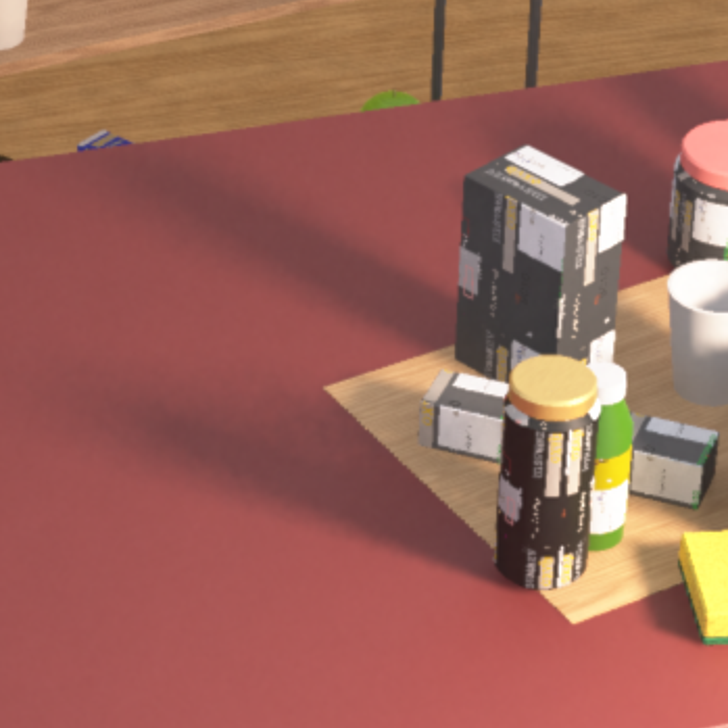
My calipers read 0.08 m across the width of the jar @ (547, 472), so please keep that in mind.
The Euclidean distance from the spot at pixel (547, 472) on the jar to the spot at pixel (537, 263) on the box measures 0.3 m.
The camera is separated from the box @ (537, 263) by 3.06 m.
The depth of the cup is 3.08 m.
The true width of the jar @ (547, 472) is 0.08 m.
